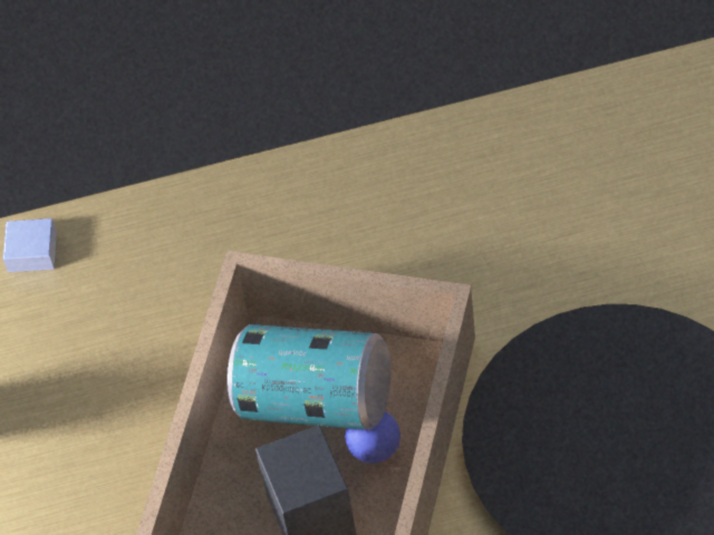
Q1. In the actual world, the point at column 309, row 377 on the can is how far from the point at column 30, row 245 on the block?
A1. 0.33m.

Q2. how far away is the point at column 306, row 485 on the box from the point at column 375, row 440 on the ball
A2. 0.08m.

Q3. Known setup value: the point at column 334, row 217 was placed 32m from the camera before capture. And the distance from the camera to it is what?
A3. It looks closer to 1.96m, so I'd double-check that 32m.

